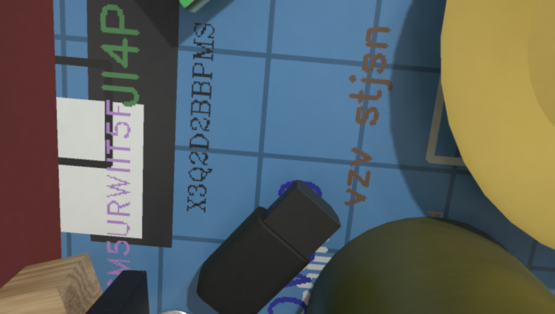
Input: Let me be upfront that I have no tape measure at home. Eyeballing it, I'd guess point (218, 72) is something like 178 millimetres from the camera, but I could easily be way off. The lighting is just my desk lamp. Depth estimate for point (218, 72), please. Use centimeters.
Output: 15.5 centimetres.
